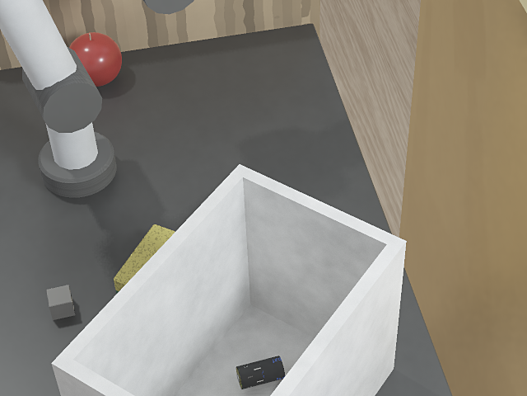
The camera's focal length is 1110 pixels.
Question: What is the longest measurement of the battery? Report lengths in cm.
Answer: 5 cm.

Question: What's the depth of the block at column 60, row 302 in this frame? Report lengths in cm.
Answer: 130 cm.

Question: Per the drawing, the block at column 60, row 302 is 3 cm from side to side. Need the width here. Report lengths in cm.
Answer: 3 cm.

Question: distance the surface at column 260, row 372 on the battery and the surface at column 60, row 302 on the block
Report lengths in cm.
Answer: 28 cm.

